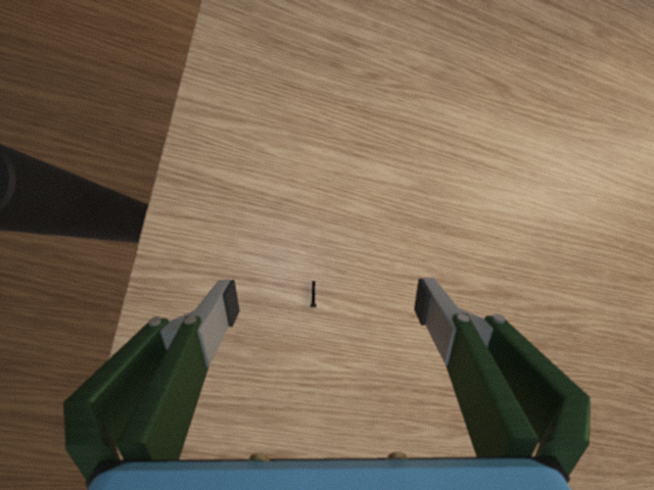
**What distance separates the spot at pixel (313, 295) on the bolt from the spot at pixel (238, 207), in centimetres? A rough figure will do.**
13 cm.

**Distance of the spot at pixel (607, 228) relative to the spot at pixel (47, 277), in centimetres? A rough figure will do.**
132 cm.

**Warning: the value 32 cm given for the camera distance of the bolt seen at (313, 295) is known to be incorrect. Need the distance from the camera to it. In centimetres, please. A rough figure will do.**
33 cm.

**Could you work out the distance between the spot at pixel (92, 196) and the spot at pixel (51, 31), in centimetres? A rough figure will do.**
90 cm.

